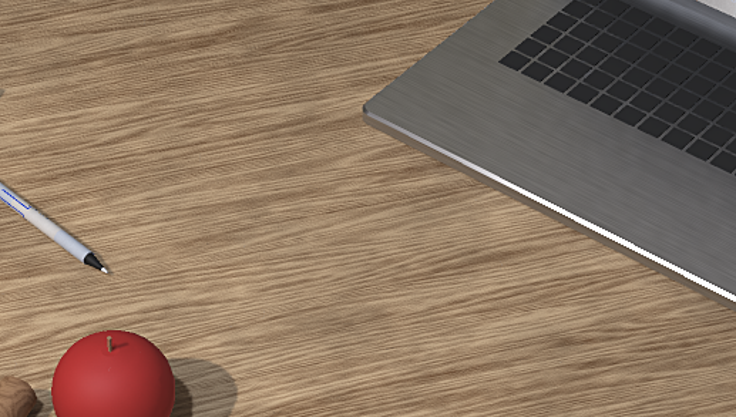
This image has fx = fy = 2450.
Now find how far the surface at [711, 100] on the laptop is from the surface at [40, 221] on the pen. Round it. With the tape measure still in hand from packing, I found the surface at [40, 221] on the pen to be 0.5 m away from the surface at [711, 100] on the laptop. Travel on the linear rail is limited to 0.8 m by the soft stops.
0.5 m

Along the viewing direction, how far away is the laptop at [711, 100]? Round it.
1.8 m

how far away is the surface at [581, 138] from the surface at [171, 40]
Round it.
0.3 m

